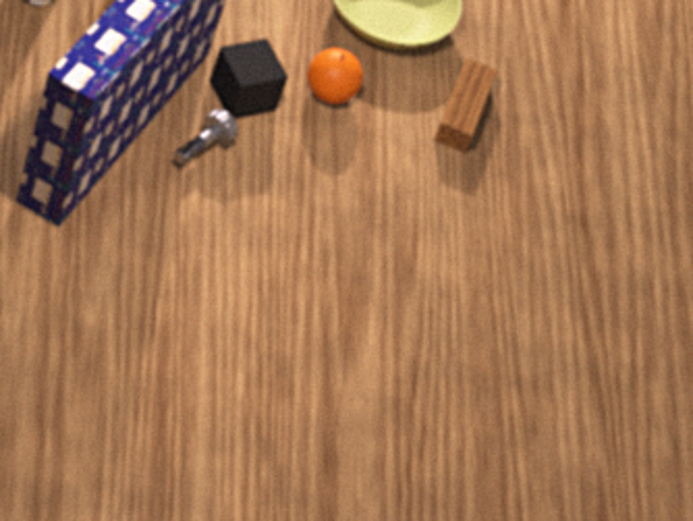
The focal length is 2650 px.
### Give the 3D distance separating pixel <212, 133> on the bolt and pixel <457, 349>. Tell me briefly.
Estimated: 1.1 feet.

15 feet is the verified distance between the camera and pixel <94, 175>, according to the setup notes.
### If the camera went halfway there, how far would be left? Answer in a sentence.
It works out to 7.5 feet.

